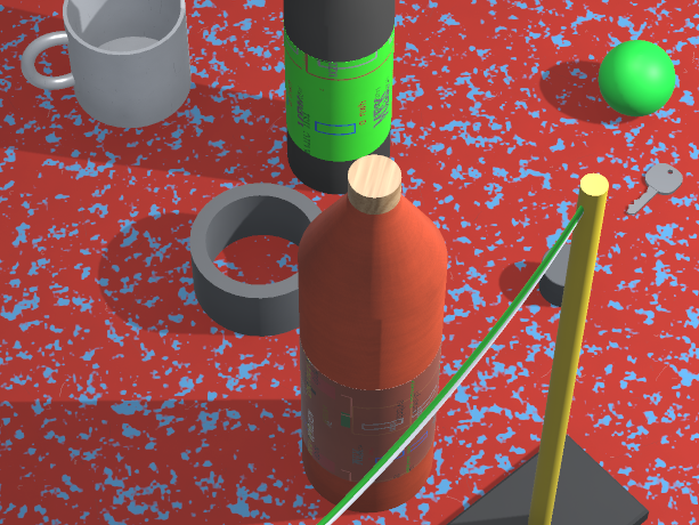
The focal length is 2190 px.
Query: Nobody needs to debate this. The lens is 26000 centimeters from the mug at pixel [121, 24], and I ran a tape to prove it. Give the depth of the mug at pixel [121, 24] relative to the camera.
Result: It looks closer to 166 centimeters, so I'd double-check that 26000 centimeters.
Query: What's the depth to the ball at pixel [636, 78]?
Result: 160 centimeters
